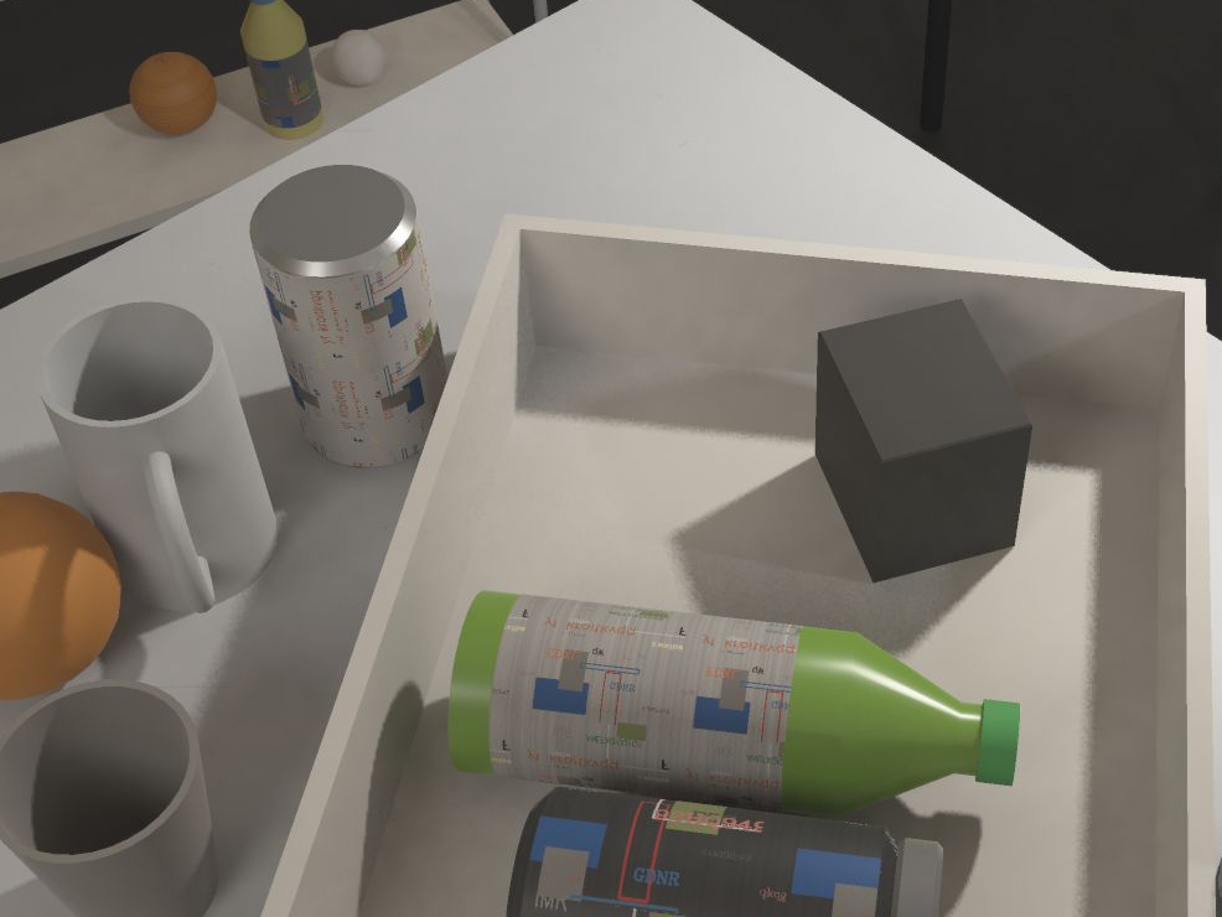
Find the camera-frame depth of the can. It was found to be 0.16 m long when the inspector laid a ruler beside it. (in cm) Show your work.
True size ≈ 16.0 cm (as stated)
Edge pixels: (319, 168), (393, 463)
Apparent size = sqrt((393 - 319)^2 + (463 - 168)^2) = 304 px
Focal length ≈ 1910 px
Distance = focal length * true size / apparent size = 1910 * 16.0 / 304 = 100.5 cm
